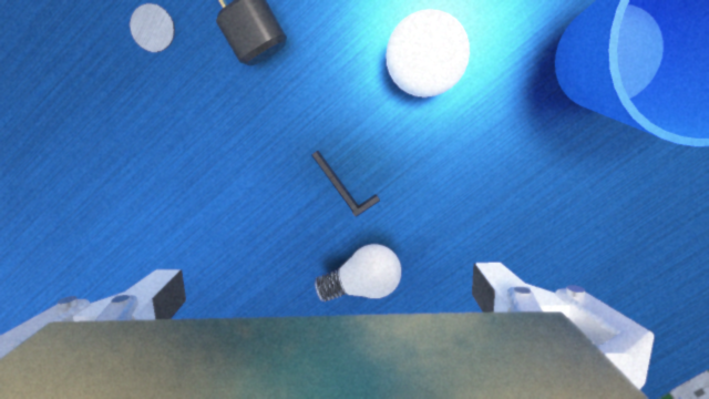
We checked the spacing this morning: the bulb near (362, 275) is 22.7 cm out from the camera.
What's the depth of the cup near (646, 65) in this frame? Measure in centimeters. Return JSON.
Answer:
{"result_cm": 21.6}
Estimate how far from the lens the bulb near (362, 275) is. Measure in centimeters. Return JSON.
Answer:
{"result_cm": 22.7}
